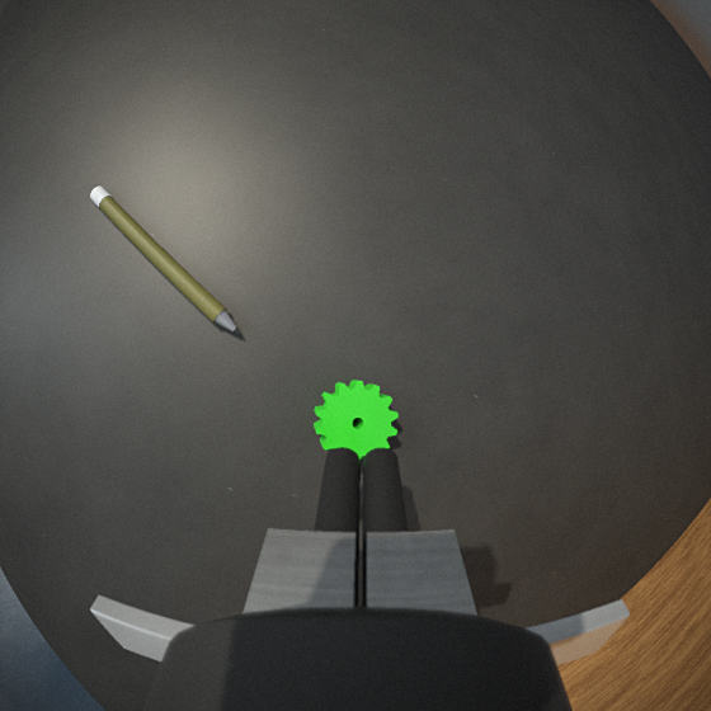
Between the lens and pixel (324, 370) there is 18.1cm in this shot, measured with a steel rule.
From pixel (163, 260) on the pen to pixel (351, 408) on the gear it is 12.2cm.
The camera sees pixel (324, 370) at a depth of 18.1cm.
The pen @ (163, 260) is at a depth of 15.9cm.
